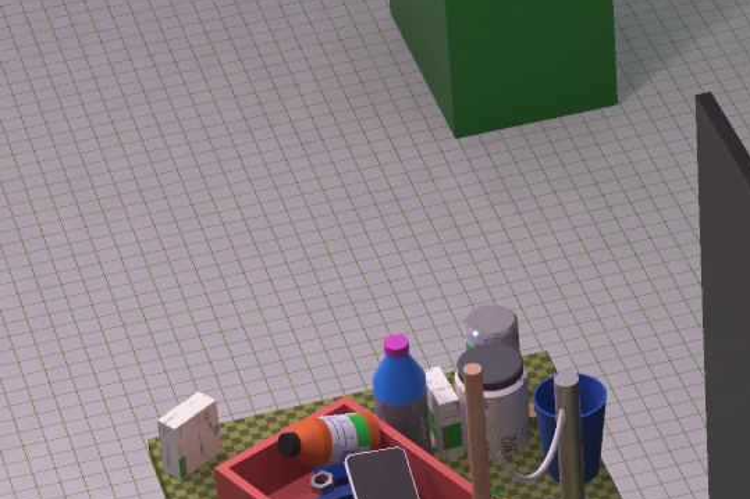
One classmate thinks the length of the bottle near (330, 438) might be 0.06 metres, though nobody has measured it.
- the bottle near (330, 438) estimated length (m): 0.13
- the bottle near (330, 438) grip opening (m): 0.06
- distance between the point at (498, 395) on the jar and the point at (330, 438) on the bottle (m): 0.21
